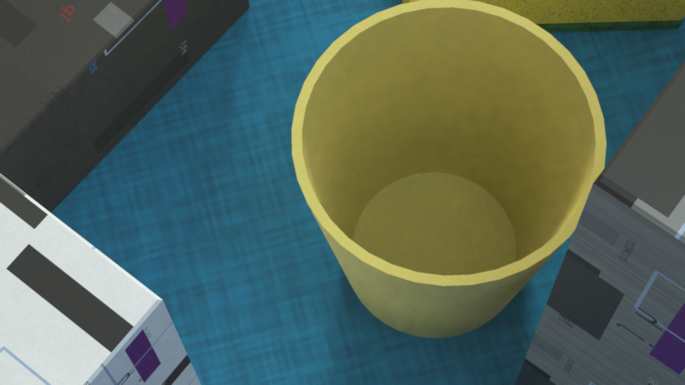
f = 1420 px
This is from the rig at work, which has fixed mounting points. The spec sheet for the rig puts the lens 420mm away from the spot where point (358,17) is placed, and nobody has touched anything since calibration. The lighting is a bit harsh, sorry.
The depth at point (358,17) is 420mm.
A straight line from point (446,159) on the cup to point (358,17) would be 57mm long.
